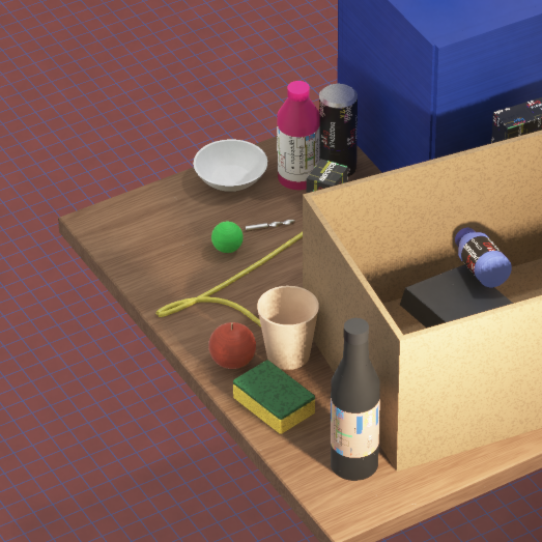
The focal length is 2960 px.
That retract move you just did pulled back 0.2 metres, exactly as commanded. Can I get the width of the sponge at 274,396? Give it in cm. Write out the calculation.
Depth ≈ 375.5 cm
Edges: (258, 417), (289, 377)
Apparent size = √((289 - 258)² + (417 - 377)²) = 51 px
Actual size = depth · apparent size / focal length = 375.5 · 51 / 2960 = 6.5 cm
